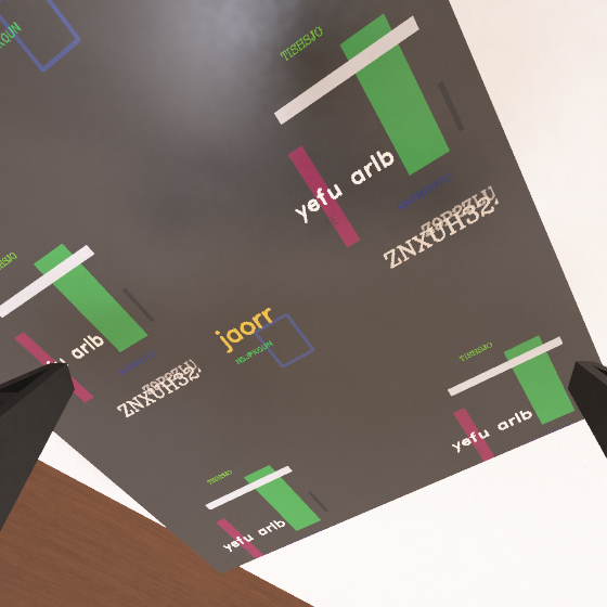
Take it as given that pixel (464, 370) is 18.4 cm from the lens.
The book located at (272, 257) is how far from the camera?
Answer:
16.2 cm
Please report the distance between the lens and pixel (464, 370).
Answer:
18.4 cm
